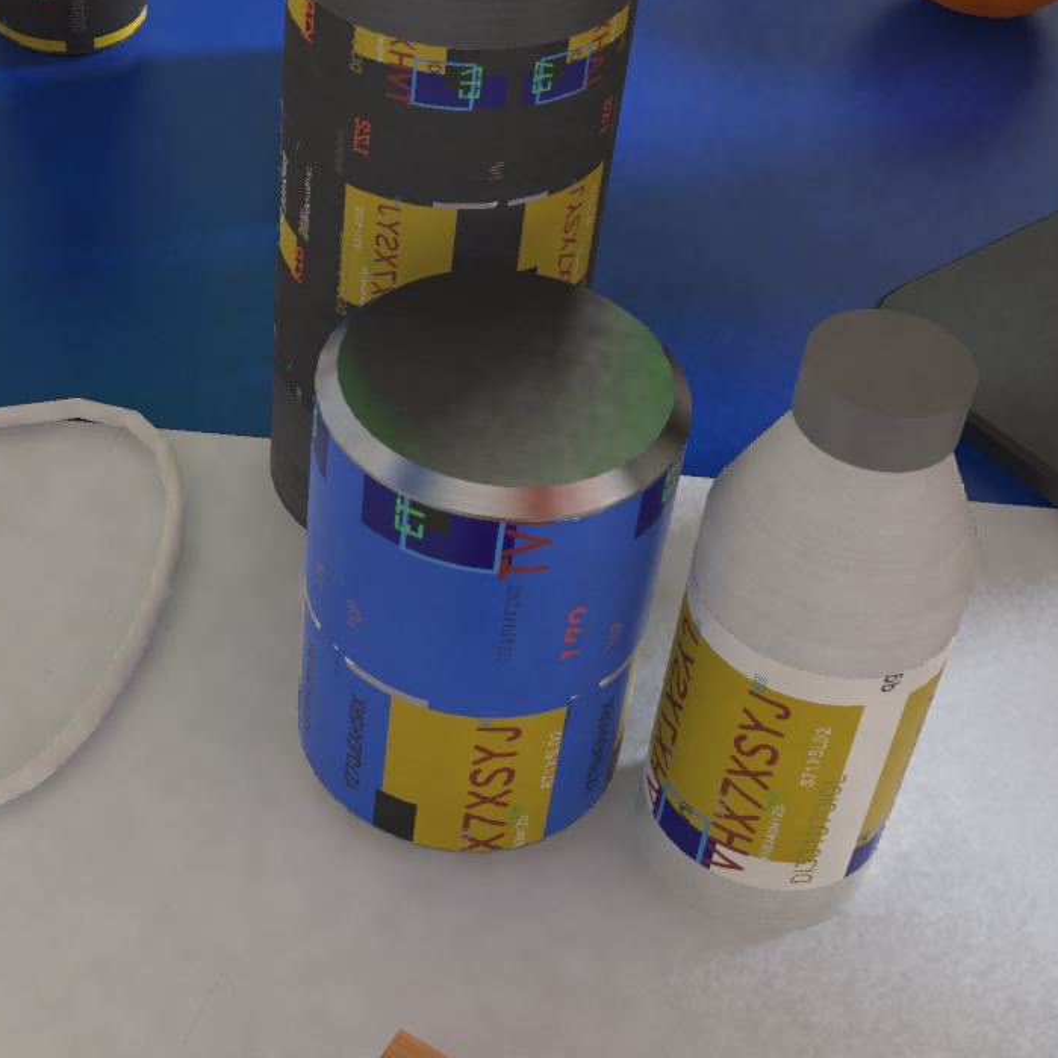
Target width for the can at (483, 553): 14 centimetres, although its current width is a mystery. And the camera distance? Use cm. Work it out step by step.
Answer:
Real span ≈ 7.1 cm
Opposite edges: (307, 523), (652, 598)
Span in the image = √((652 - 307)² + (598 - 523)²) = 353 px
Focal length ≈ 2070 px
Depth = focal length · real span / span in the image = 2070 · 7.1 / 353 = 41.6 cm
